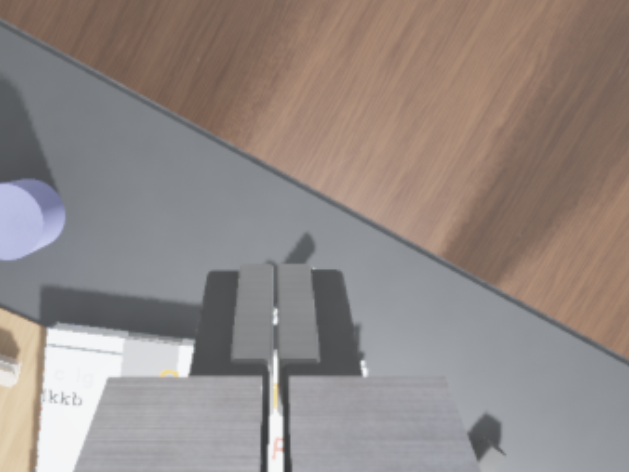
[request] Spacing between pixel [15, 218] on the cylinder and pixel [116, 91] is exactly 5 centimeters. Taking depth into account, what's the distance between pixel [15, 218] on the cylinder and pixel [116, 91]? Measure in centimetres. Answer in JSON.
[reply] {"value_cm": 5}
